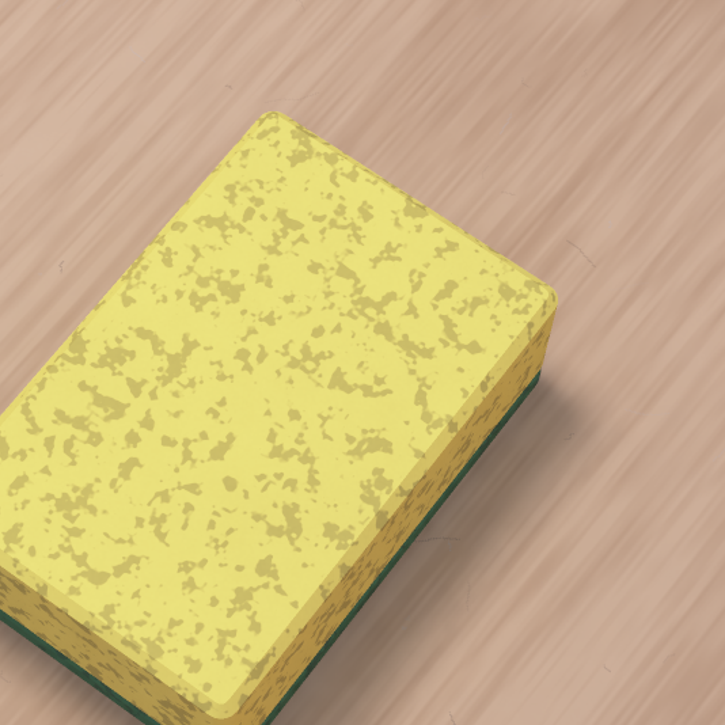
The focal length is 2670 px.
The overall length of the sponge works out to 10.8 cm.
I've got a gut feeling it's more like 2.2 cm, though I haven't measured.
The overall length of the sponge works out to 10.8 cm.
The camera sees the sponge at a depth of 47.9 cm.
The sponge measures 7.3 cm across.
